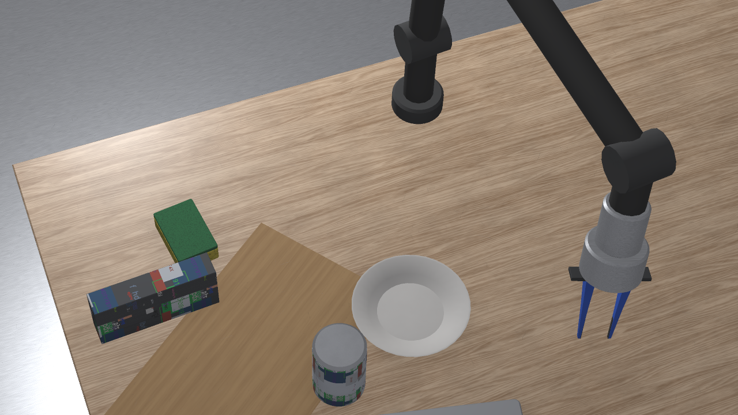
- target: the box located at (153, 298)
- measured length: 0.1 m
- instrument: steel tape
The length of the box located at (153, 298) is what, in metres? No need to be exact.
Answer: 0.1 m
